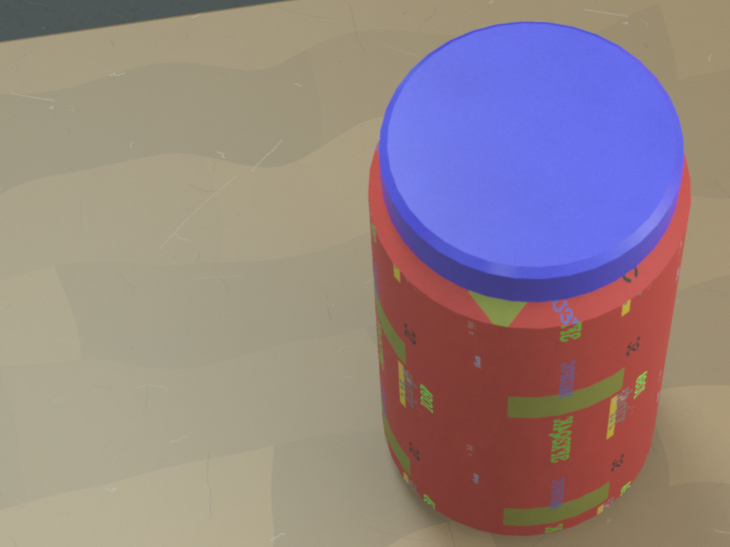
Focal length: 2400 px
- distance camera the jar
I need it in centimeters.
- 54.6 centimeters
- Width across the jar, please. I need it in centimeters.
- 7.6 centimeters
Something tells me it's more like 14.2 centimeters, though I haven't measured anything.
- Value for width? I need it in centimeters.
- 7.6 centimeters
